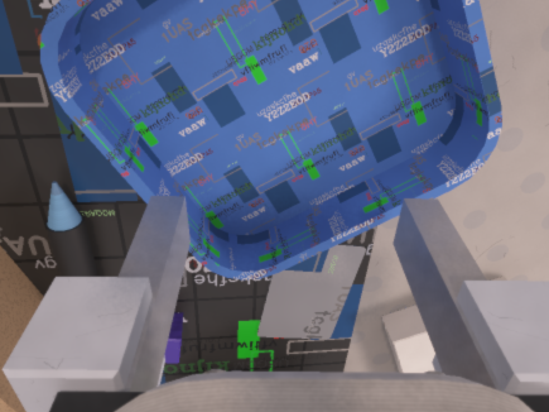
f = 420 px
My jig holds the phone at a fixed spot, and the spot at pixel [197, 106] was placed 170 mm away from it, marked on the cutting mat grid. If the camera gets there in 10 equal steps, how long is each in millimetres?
Going by the figure you gave, it's 17 mm.

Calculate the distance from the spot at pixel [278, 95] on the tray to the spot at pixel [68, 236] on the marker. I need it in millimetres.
It comes to 109 mm.

